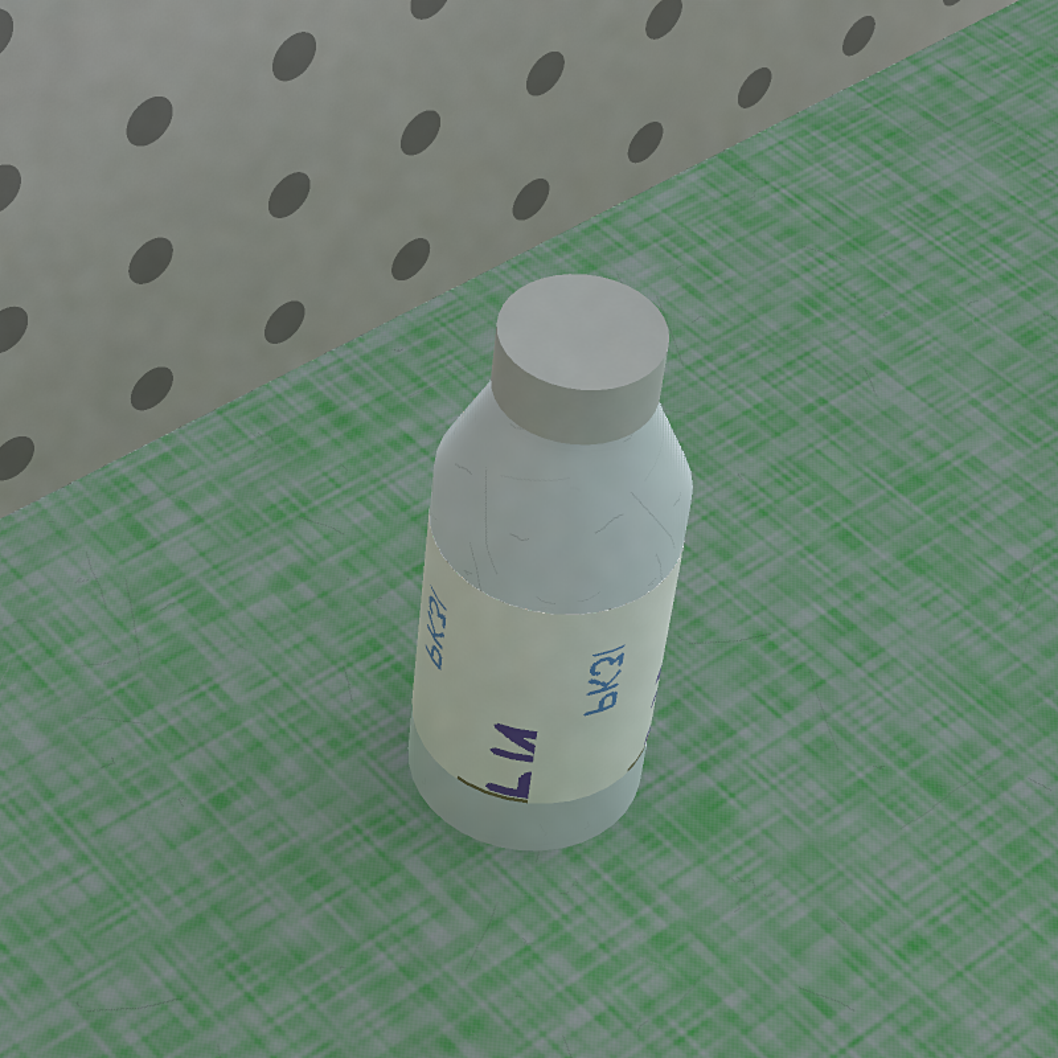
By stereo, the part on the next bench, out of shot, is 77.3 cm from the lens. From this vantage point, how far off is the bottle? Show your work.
Real size ≈ 4.6 cm
Opposite edges: (426, 541), (675, 582)
Size in the image = sqrt((675 - 426)^2 + (582 - 541)^2) = 252 px
Focal length ≈ 2890 px
Depth = focal length * real size / size in the image = 2890 * 4.6 / 252 = 52.8 cm
